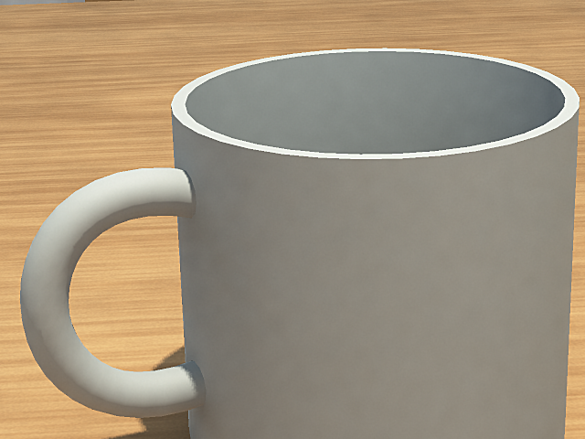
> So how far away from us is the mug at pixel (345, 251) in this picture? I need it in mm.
283
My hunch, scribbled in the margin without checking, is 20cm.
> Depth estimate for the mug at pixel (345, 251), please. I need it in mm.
283
